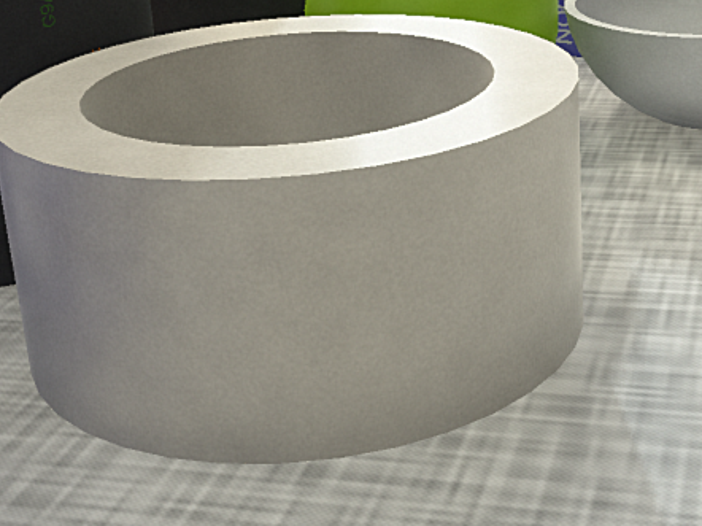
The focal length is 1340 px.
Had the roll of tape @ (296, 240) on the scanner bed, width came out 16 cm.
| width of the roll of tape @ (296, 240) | 16 cm. |
